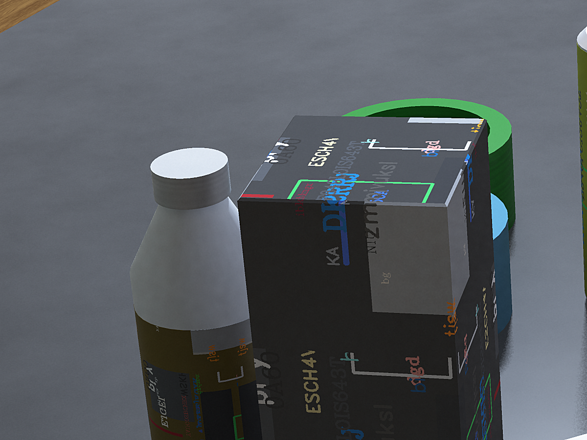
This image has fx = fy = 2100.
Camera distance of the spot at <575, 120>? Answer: 1.192 m
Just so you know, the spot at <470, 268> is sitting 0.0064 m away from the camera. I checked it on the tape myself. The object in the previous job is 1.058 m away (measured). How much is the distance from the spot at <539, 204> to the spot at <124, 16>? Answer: 0.436 m
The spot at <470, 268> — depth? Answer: 0.0064 m can't be right. It looks like about 0.695 m.
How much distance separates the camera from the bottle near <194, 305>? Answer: 0.804 m
